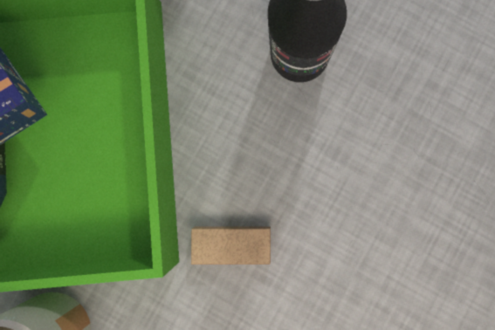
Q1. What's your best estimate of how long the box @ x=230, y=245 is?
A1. 74 millimeters.

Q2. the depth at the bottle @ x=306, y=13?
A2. 352 millimeters.

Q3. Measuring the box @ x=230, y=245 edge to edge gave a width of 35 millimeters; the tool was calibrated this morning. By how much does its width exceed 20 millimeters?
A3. 15 millimeters.

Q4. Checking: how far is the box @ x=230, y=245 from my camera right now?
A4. 507 millimeters.

